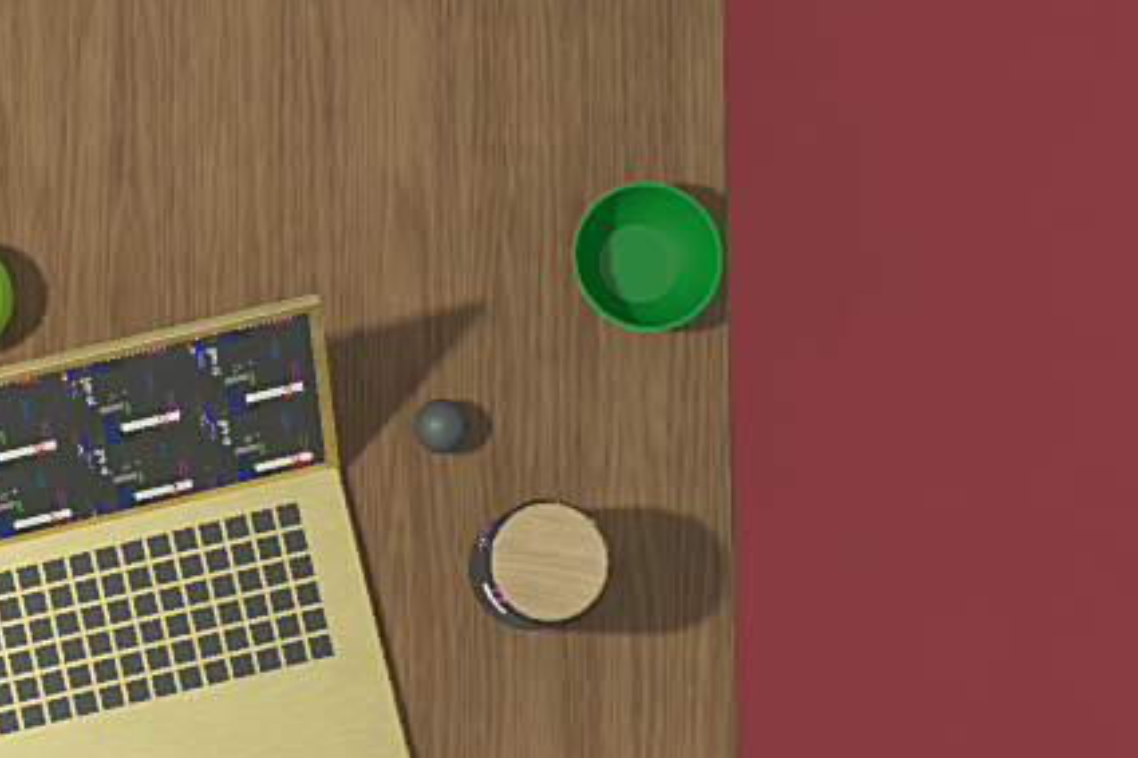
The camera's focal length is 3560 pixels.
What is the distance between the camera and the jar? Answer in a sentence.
Along the camera's viewing axis, the jar is 2.41 m out.
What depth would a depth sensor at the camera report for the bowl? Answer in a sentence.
The camera sees the bowl at a depth of 2.58 m.
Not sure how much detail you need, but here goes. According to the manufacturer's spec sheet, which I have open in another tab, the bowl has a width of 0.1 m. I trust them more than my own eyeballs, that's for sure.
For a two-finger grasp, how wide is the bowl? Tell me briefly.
The bowl has a width of 0.1 m.
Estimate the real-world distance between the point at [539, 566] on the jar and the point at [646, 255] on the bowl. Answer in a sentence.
In the real scene, the point at [539, 566] on the jar and the point at [646, 255] on the bowl are separated by 0.27 m, point to point.
